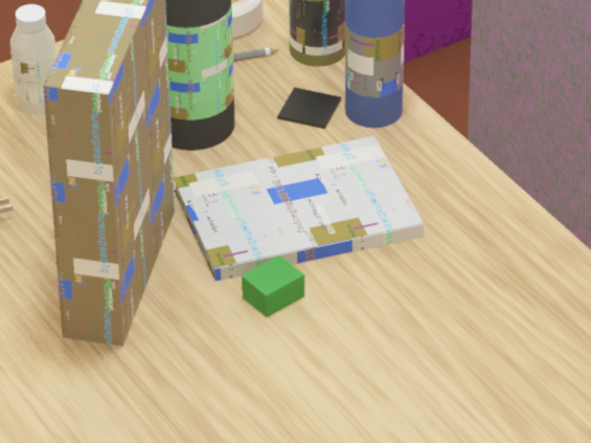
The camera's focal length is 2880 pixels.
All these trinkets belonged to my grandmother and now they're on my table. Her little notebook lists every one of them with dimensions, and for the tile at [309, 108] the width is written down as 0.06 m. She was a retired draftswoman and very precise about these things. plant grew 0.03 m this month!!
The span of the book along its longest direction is 0.25 m.
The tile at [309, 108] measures 0.06 m across.
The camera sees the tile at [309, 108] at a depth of 3.46 m.
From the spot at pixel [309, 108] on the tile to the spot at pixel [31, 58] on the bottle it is 0.34 m.
